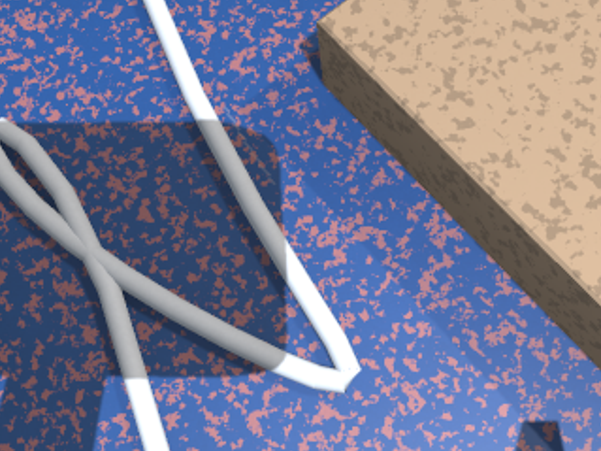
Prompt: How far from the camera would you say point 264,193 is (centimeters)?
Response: approximately 20.6 centimetres

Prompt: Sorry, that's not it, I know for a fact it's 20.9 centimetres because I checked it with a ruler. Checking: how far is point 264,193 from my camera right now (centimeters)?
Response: 20.9 centimetres

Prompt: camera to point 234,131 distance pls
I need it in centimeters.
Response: approximately 21.6 centimetres

